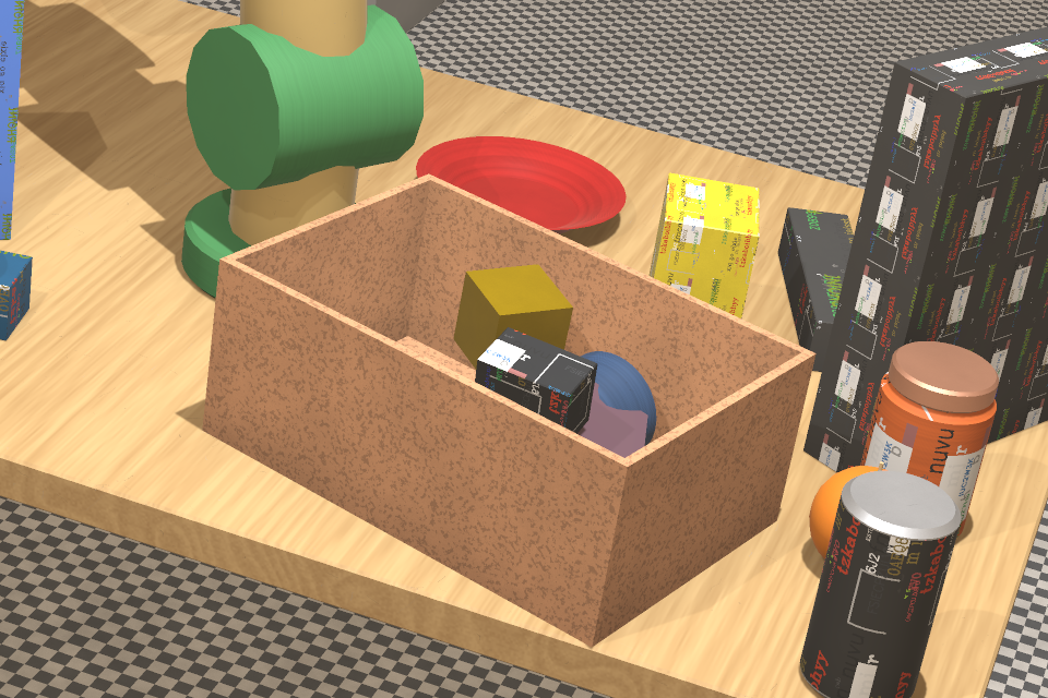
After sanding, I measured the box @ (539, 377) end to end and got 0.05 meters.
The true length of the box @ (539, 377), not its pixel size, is 0.05 meters.
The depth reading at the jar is 1.12 meters.
